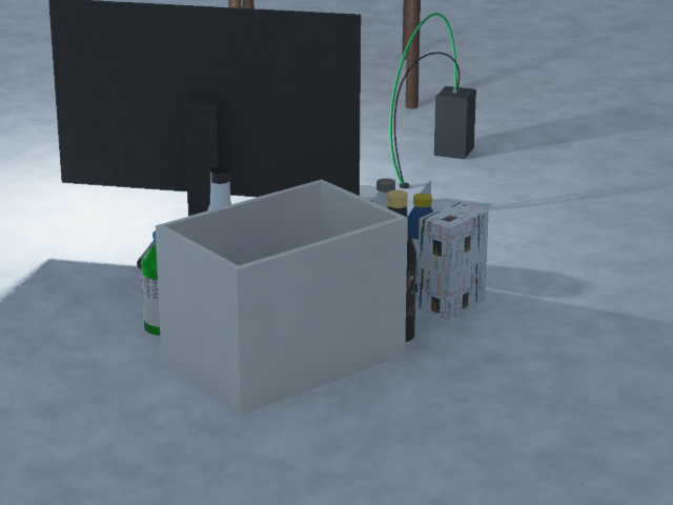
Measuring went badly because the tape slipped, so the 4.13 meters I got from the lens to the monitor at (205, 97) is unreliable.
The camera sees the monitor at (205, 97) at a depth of 2.62 meters.
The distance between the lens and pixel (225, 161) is 2.65 meters.
